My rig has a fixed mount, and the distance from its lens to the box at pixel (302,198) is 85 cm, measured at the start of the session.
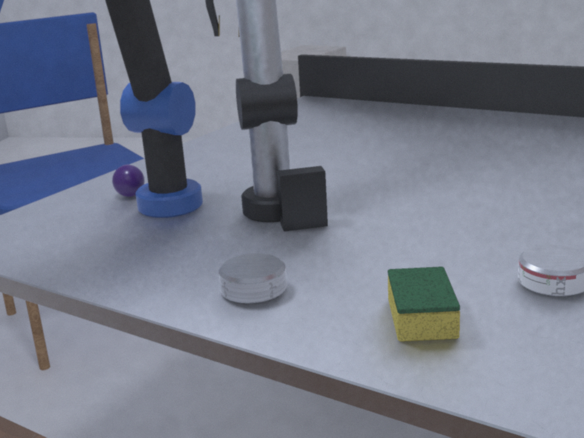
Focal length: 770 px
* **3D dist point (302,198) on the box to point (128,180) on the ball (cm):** 26
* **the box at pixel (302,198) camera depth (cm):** 85
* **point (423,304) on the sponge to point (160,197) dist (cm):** 41
